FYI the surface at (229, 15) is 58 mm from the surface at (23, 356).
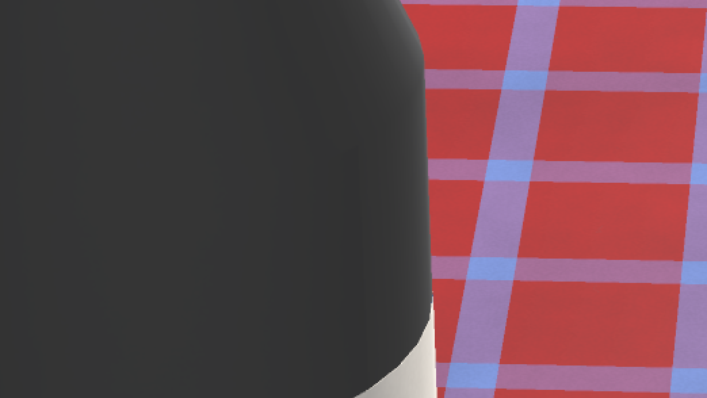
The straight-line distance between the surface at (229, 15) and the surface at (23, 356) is 58 mm.
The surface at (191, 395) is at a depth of 614 mm.
